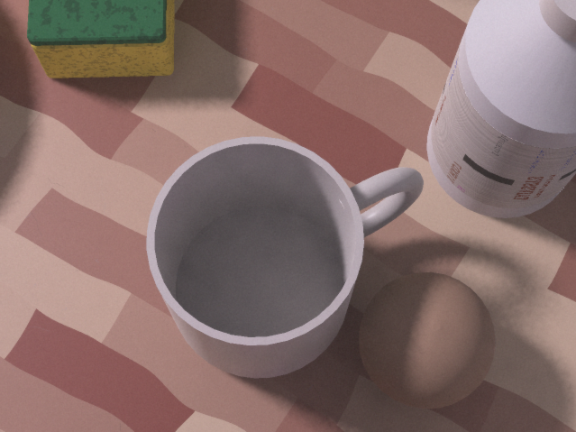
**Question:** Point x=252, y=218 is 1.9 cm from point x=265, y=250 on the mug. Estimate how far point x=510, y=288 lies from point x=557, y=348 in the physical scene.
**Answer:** About 3.9 cm

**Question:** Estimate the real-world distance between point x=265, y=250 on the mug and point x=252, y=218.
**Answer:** 1.9 cm

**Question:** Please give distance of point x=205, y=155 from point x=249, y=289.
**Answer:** About 10.2 cm

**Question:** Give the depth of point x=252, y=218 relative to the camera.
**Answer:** About 53.2 cm

